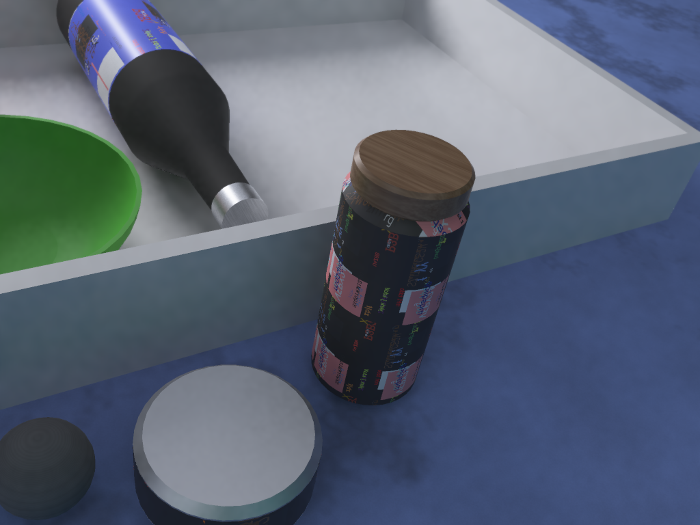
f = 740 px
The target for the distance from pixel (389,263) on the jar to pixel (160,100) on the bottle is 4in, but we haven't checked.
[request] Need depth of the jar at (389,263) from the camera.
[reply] It's about 13in away.
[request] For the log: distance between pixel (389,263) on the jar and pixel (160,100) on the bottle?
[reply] I get 9.1in.
